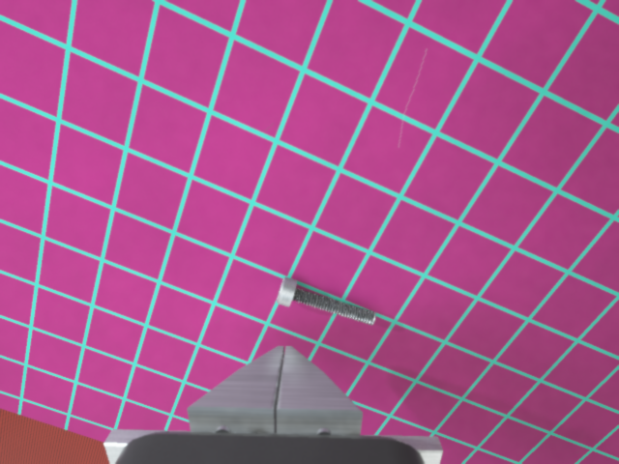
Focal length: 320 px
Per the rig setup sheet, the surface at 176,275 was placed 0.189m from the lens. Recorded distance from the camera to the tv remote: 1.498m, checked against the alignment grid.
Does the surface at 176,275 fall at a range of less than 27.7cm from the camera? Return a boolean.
True

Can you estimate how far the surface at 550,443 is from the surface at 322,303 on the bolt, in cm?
It comes to 19.4cm.

